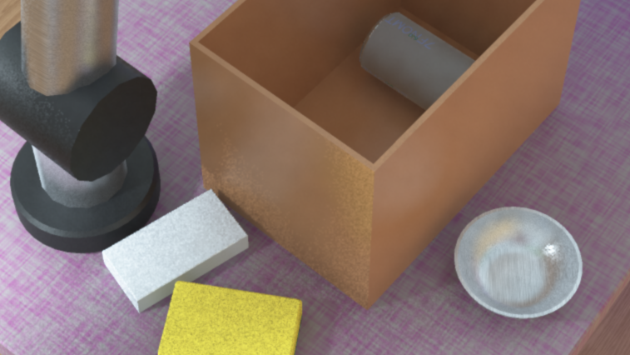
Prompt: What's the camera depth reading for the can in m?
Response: 1.46m

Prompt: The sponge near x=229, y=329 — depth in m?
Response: 1.32m

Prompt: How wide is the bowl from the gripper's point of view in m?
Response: 0.11m

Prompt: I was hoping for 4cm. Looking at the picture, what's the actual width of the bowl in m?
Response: 0.11m

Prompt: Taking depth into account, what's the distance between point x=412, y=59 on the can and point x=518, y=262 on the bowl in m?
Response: 0.22m

